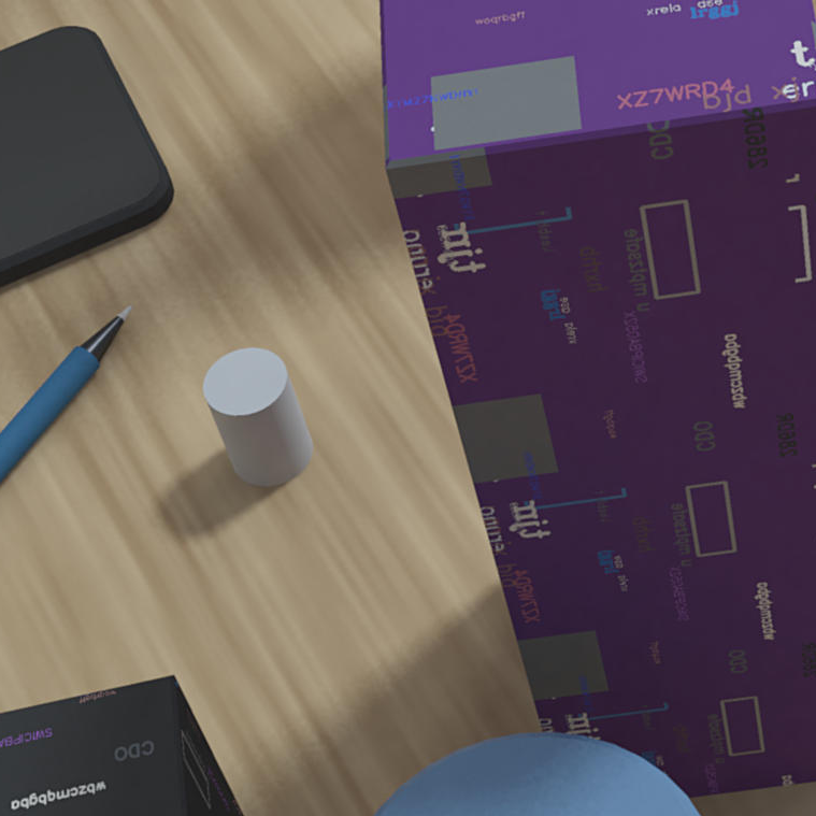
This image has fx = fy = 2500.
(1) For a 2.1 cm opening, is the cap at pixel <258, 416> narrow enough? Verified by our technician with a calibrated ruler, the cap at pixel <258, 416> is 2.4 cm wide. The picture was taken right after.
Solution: no
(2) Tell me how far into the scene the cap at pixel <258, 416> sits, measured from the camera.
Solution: Depth: 71 cm.
